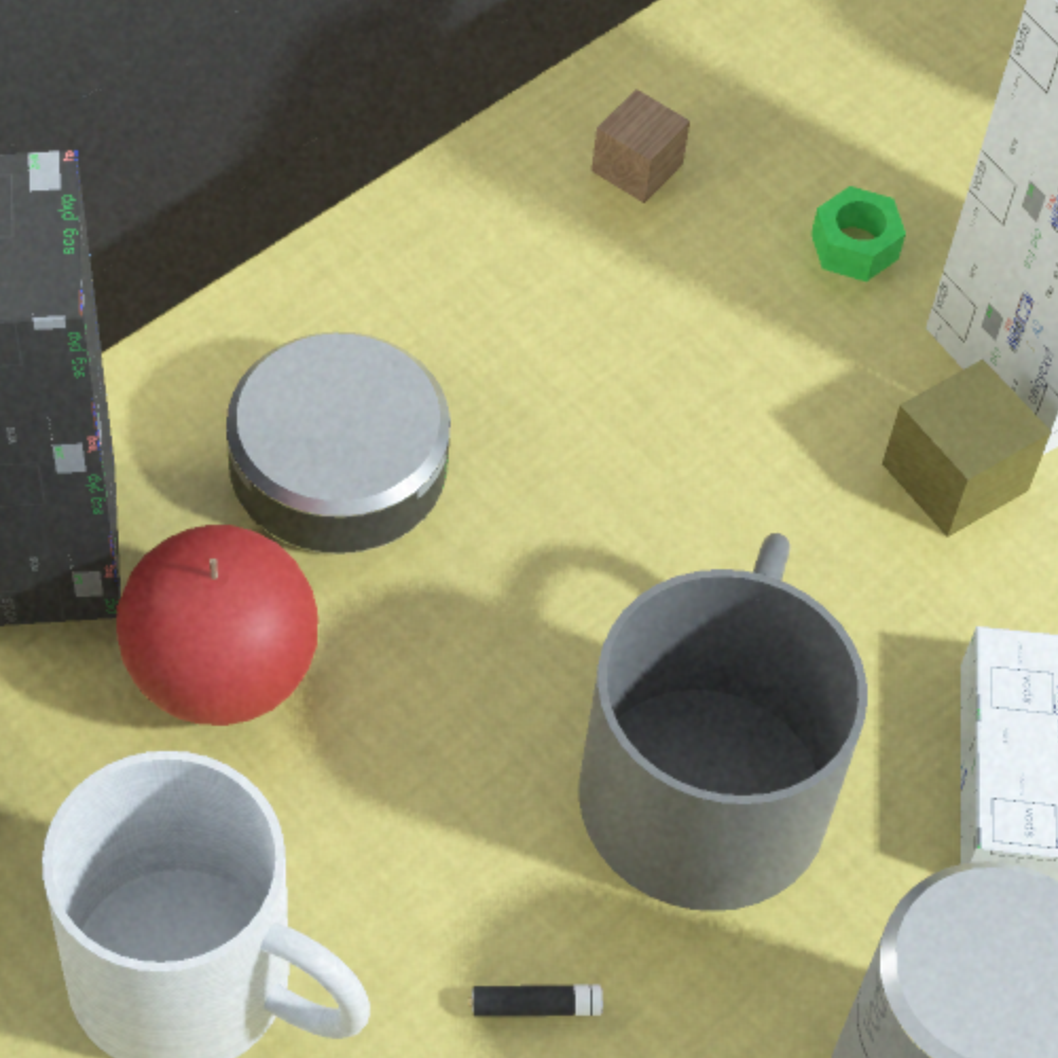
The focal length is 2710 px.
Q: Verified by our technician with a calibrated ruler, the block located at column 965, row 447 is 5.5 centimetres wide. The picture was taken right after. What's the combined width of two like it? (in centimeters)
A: Going by the figure you gave, it's 11 cm.
